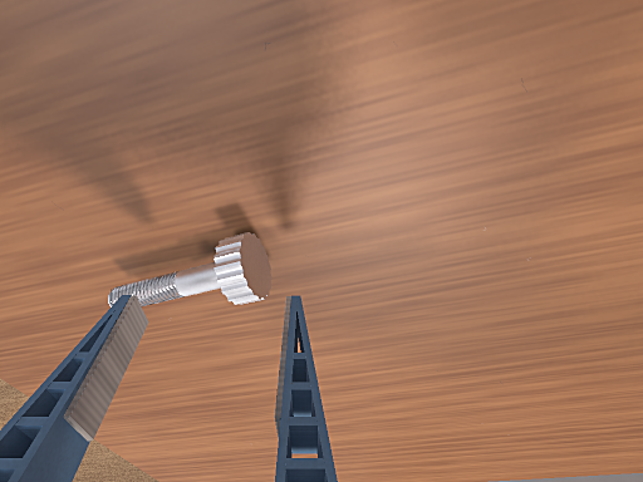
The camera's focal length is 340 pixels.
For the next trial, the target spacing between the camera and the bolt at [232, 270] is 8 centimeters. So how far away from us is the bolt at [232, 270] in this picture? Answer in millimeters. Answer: 110
